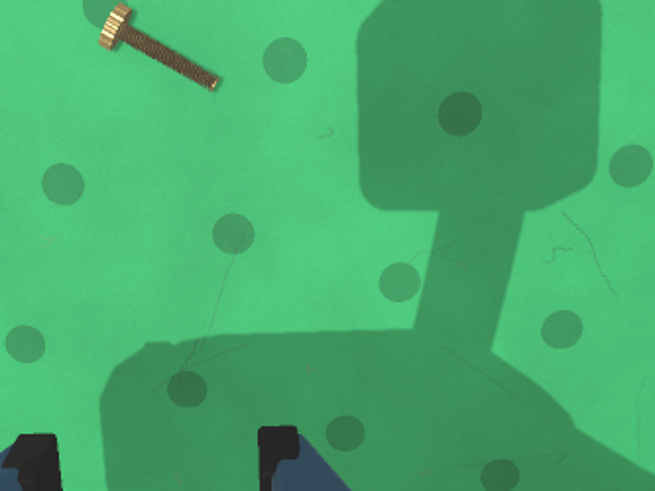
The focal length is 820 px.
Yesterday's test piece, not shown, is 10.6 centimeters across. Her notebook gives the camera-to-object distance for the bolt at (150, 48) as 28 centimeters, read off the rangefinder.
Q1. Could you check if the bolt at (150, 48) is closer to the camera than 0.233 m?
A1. no

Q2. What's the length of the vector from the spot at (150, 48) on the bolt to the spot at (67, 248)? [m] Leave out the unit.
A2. 0.083

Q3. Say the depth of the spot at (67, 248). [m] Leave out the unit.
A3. 0.304

